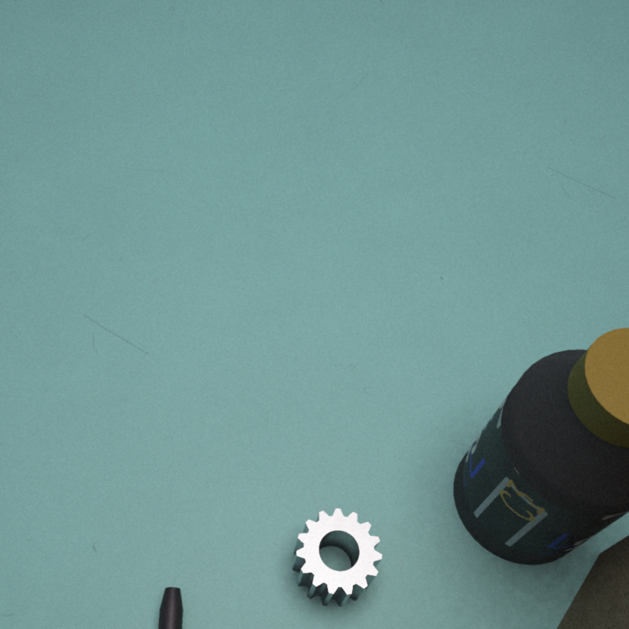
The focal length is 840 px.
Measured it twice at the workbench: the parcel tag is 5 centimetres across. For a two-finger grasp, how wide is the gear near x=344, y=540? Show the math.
Depth: about 28.5 cm
Endpoints: (295, 546), (376, 570)
Size in pixels = sqrt((376 - 295)^2 + (570 - 546)^2) = 84 px
True size = depth * size in pixels / focal length = 28.5 * 84 / 840 = 2.9 cm
